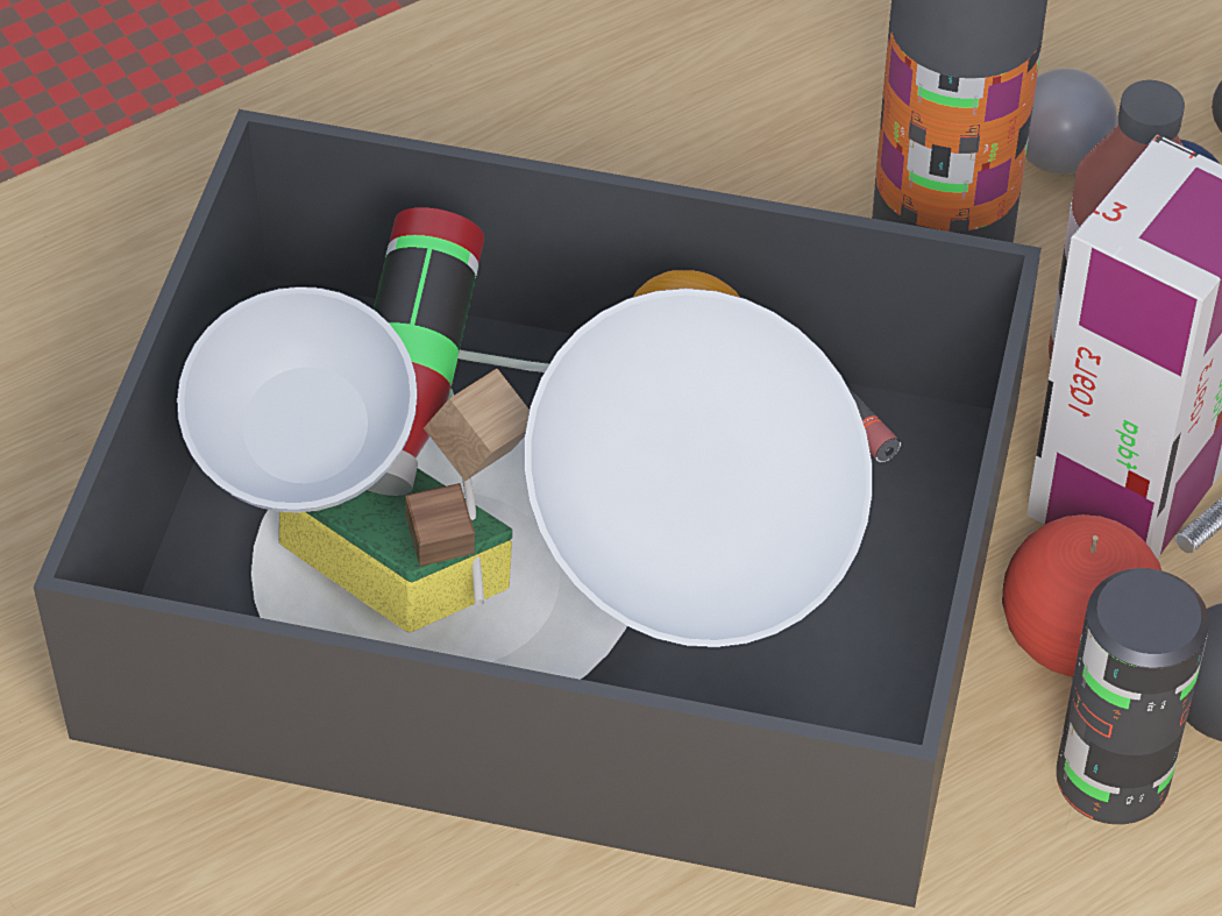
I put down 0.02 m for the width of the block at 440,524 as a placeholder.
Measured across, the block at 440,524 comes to 0.03 m.
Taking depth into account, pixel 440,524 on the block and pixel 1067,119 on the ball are 0.44 m apart.
